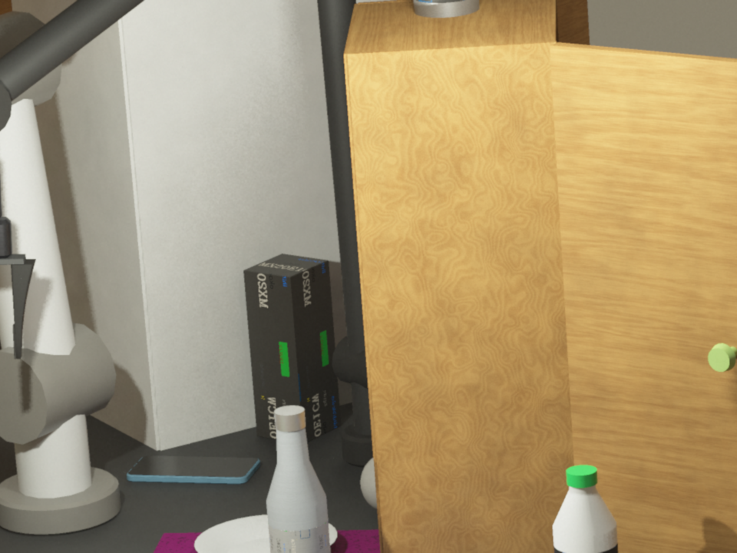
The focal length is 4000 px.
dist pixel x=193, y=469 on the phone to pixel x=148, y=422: 0.13 metres
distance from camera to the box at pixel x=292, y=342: 4.55 metres
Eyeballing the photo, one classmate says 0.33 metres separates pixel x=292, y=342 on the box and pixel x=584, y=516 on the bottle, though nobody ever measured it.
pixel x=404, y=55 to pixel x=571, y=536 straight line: 0.5 metres
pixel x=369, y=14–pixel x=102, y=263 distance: 0.68 metres
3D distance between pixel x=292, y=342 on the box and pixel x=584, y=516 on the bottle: 0.76 metres
